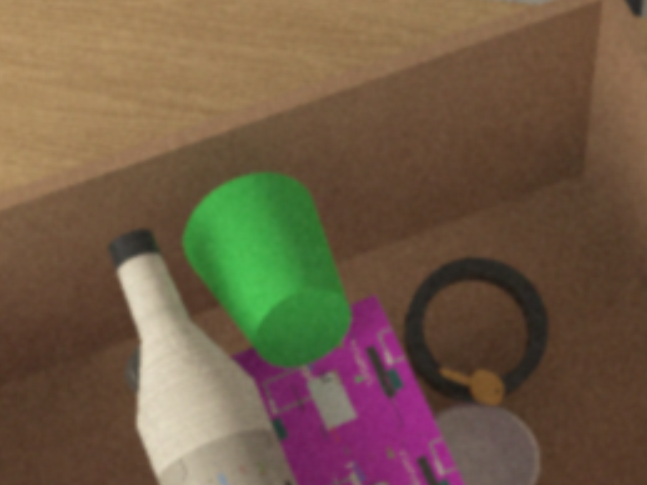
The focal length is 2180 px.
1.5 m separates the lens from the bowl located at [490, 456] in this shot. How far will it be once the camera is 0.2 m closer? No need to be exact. 1.3 m.
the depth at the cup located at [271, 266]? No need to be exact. 1.3 m.
